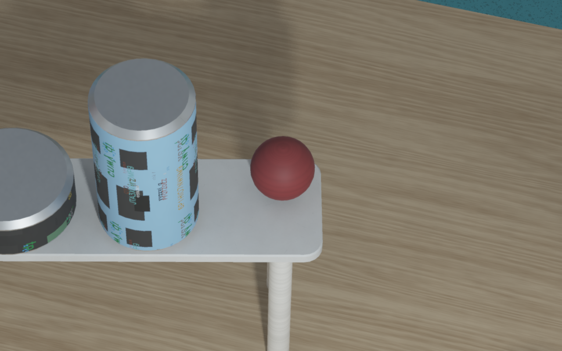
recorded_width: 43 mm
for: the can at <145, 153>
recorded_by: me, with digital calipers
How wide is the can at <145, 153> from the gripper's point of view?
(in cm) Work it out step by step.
Real span ≈ 4.3 cm (as stated)
No estimate is needed, so the answer is 4.3 cm.
